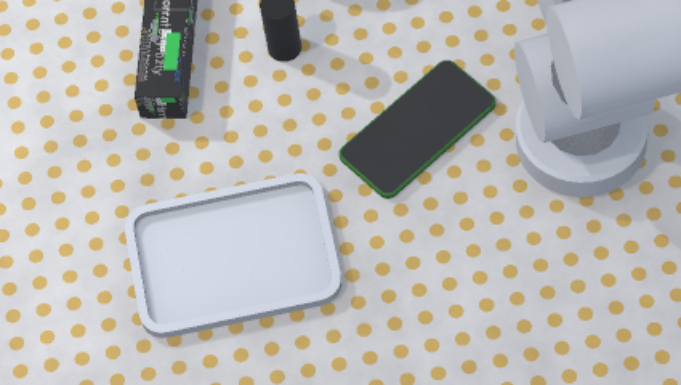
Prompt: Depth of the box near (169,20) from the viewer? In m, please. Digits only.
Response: 2.14

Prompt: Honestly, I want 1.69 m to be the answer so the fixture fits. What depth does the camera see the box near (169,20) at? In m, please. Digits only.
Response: 2.14

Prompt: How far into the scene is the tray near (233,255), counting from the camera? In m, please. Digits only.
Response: 2.06

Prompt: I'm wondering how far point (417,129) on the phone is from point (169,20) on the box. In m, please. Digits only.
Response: 0.25

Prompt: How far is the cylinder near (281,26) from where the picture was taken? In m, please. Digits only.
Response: 2.11

